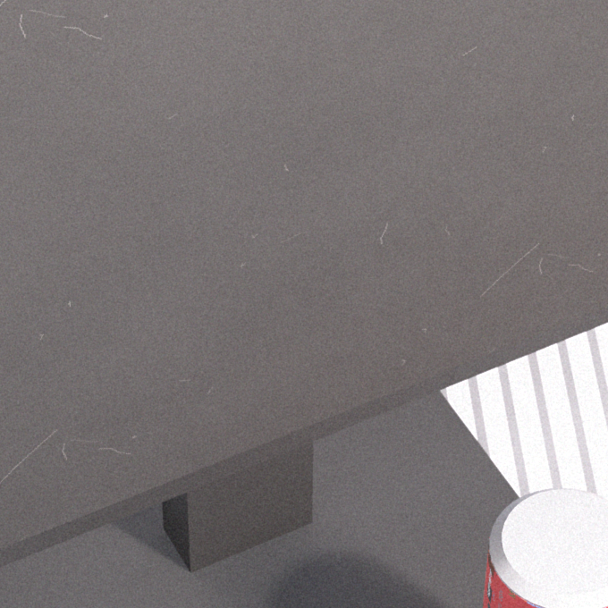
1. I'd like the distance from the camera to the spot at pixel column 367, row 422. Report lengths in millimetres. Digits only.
1044
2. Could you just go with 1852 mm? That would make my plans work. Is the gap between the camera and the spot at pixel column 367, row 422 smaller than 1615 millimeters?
Yes.
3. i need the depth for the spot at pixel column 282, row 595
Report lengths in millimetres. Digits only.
982
